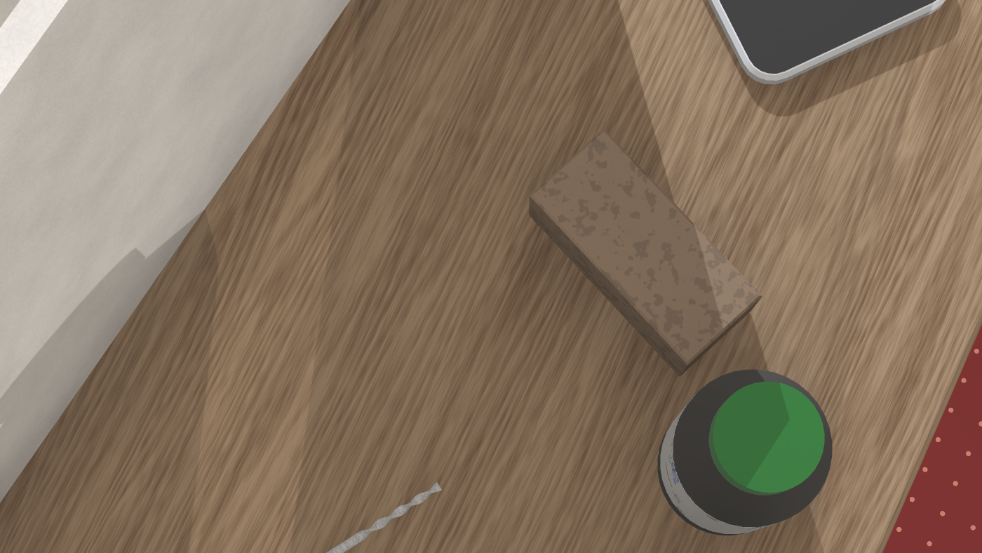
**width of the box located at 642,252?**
4 cm

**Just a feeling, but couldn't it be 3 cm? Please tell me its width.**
4 cm

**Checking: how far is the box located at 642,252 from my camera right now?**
63 cm

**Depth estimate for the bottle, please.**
54 cm

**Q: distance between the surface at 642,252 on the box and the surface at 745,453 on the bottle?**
11 cm

